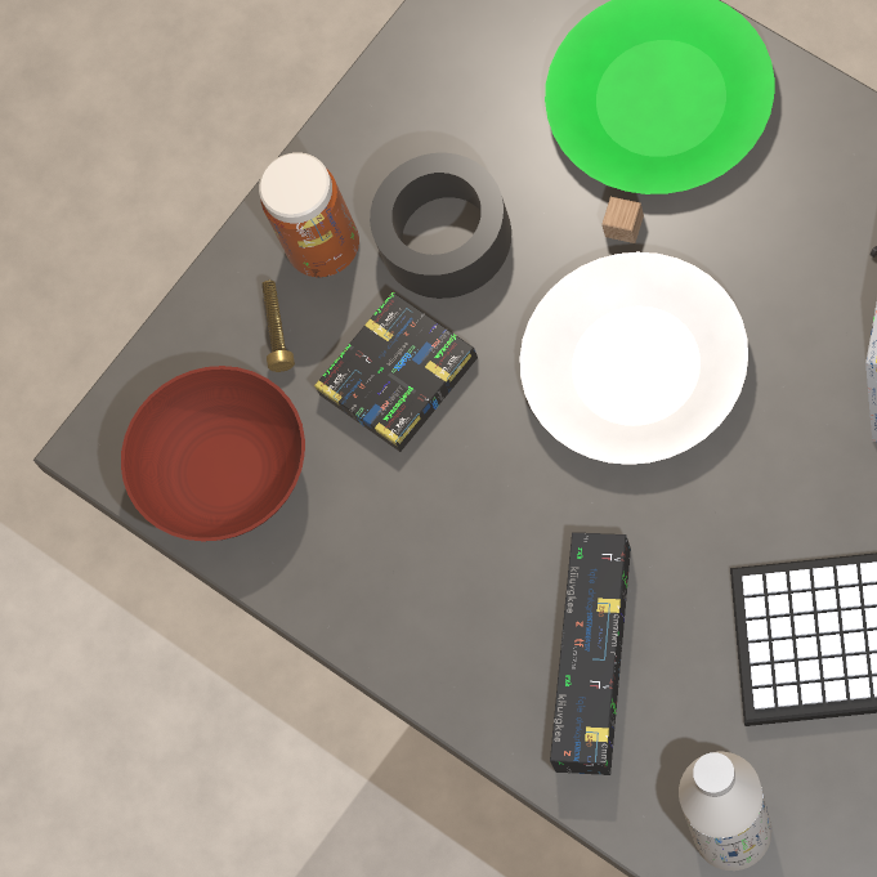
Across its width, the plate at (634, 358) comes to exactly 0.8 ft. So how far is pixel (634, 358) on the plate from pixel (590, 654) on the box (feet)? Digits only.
1.1
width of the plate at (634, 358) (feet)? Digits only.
0.8
